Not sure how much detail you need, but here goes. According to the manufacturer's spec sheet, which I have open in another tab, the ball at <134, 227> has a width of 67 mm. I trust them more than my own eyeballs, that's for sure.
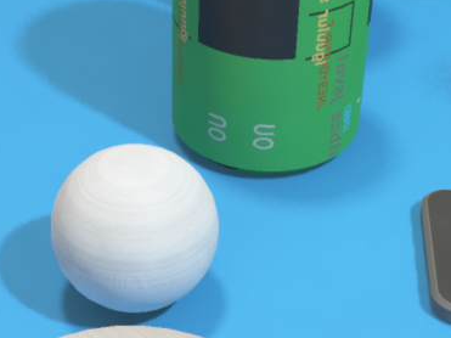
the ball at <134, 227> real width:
67 mm
